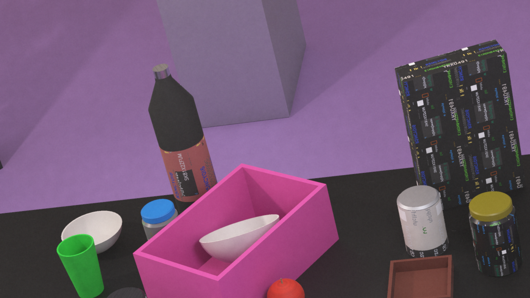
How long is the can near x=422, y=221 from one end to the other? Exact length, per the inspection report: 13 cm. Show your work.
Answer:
Actual span = 13.0 cm (your figure)
No estimate is needed, so the answer is 13.0 cm.
